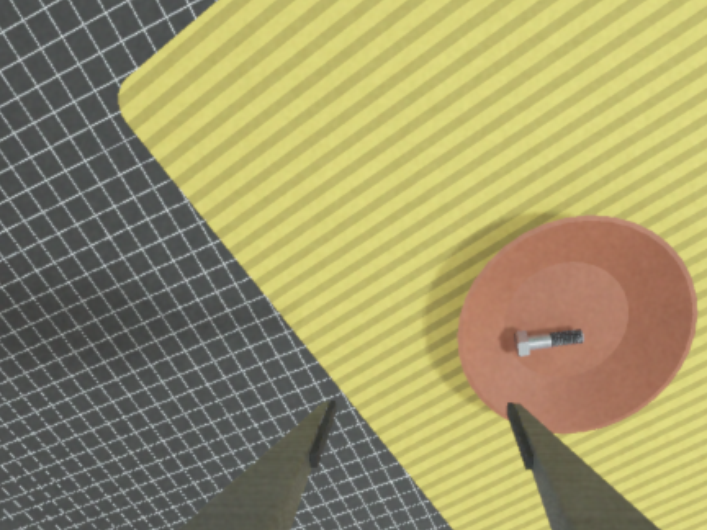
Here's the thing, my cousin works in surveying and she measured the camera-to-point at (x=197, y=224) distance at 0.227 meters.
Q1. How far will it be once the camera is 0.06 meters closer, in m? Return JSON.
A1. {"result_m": 0.167}

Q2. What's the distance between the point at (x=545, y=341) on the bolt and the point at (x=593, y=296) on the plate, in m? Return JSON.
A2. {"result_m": 0.032}

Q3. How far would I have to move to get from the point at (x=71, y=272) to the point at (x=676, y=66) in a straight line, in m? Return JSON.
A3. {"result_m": 0.289}

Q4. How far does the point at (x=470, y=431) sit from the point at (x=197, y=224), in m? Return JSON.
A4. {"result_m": 0.175}

